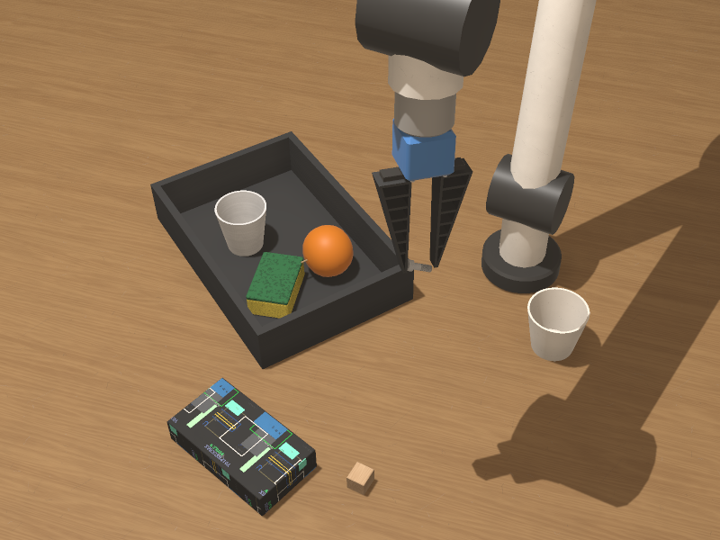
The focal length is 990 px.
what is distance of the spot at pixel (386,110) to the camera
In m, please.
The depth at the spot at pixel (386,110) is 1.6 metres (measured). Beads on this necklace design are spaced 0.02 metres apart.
1.6 metres
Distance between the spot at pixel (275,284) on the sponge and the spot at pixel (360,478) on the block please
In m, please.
0.3 metres
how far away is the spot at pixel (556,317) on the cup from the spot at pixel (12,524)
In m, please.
0.69 metres
